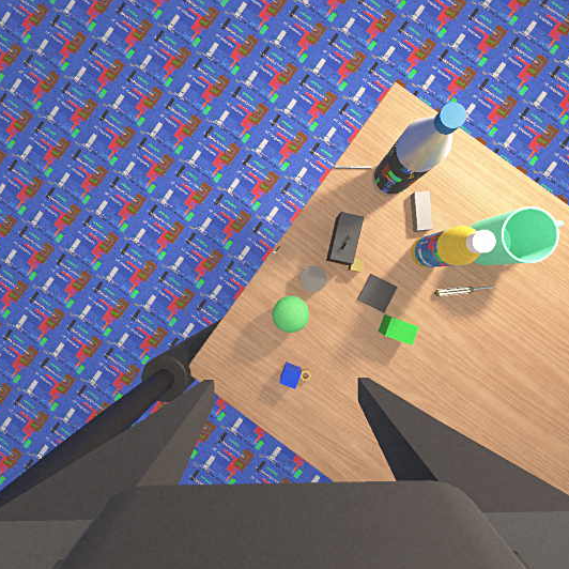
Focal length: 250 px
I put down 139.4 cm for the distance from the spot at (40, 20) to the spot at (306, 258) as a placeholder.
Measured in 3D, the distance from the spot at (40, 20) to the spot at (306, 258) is 177.1 cm.
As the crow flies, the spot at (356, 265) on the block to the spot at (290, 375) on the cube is 23.6 cm.
